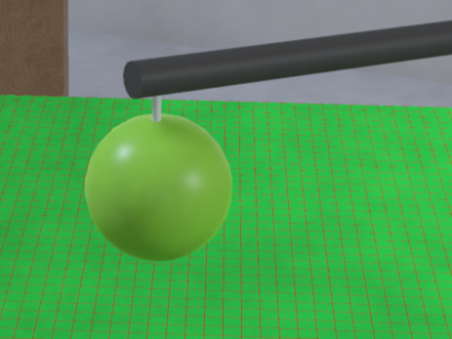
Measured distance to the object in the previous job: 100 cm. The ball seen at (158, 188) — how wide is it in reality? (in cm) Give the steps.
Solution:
Depth ≈ 45.8 cm
Endpoints: (106, 135), (210, 238)
Apparent size = √((210 - 106)² + (238 - 135)²) = 146 px
Focal length ≈ 1600 px
Actual size = depth × apparent size / focal length = 45.8 × 146 / 1600 = 4.2 cm
